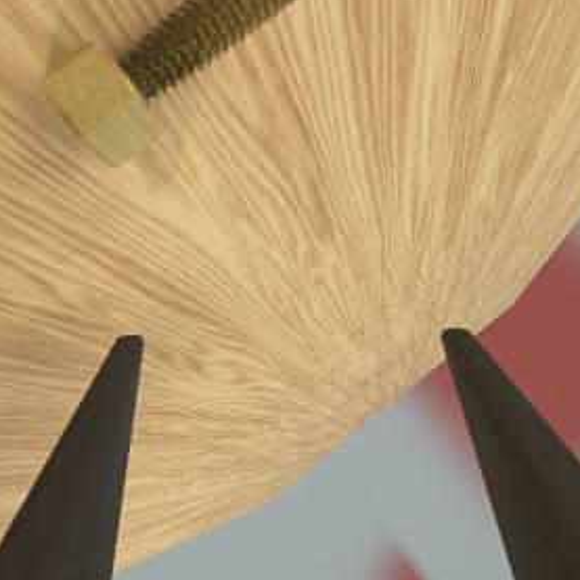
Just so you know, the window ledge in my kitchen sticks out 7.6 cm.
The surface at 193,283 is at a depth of 17.4 cm.
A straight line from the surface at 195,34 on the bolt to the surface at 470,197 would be 26.5 cm long.
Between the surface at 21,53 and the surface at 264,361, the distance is 25.1 cm.
